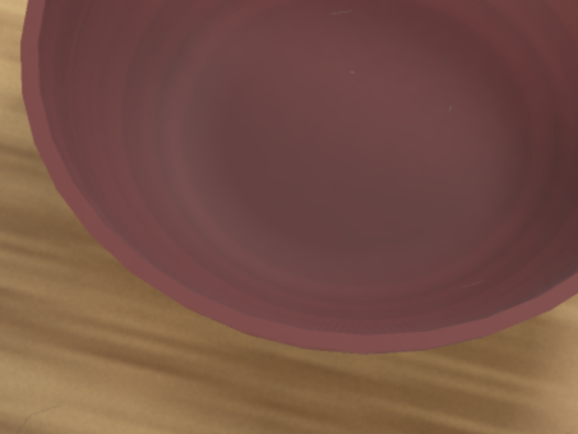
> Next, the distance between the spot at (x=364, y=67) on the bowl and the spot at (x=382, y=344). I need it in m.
Looks like 0.077 metres.
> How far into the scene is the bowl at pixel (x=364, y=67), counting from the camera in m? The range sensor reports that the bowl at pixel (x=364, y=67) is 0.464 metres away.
It's 0.464 metres away.
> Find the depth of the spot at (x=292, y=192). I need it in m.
The camera is 0.45 metres from the spot at (x=292, y=192).
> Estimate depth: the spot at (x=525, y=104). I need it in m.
It's 0.46 metres away.
